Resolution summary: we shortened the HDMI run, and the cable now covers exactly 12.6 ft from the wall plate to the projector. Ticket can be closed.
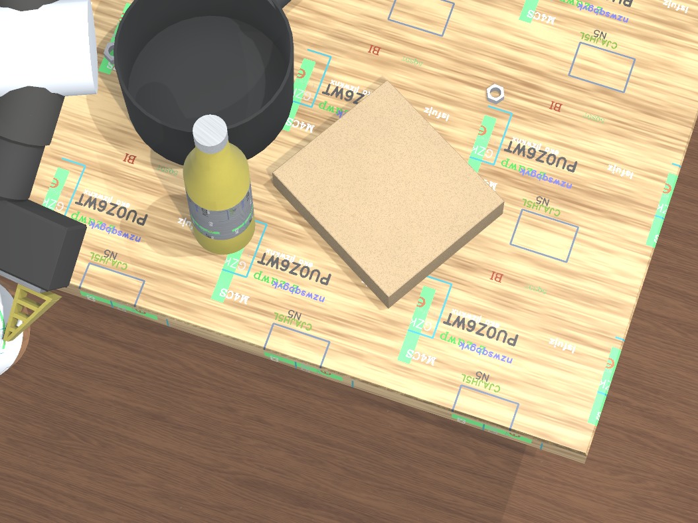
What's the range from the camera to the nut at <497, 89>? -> 7.9 ft
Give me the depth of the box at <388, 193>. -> 7.6 ft
